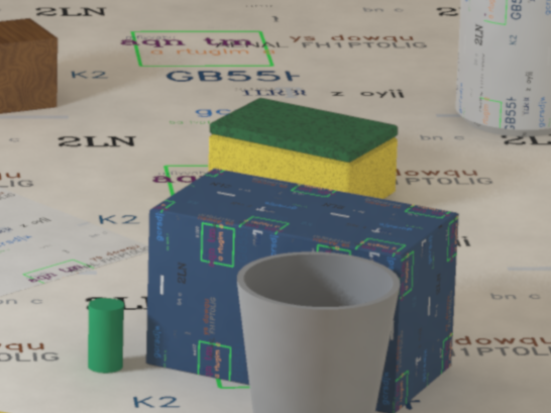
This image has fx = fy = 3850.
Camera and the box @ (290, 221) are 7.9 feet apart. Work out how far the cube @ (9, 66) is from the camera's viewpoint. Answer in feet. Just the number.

9.6

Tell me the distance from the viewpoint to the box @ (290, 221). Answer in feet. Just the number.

7.9

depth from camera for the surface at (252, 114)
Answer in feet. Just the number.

9.1

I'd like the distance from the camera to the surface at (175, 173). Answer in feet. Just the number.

9.2

